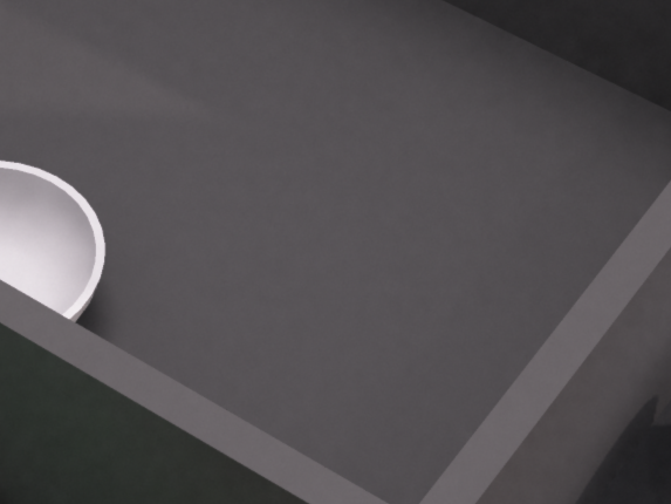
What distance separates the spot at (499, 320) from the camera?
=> Approximately 855 mm.
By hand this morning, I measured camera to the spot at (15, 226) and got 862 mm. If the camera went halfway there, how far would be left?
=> 431 mm.
